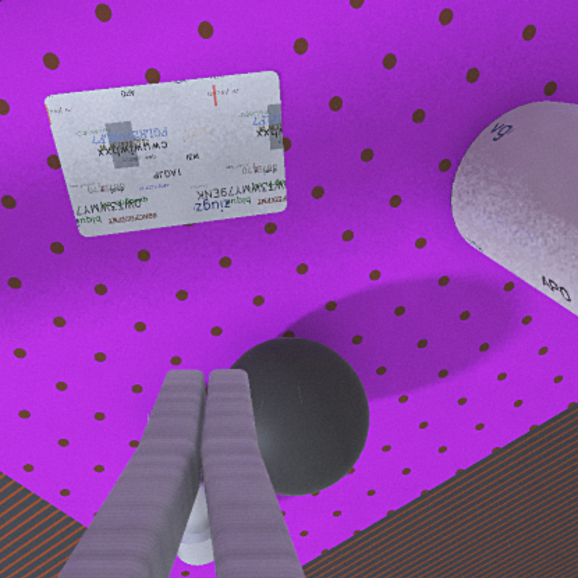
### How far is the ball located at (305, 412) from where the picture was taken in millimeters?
179

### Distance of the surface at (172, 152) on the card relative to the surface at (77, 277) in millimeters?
67

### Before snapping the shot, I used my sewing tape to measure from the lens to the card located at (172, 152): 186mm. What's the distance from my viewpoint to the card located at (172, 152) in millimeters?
186

